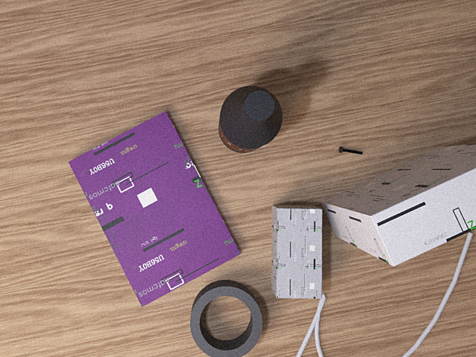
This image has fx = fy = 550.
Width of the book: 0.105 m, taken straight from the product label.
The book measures 0.105 m across.
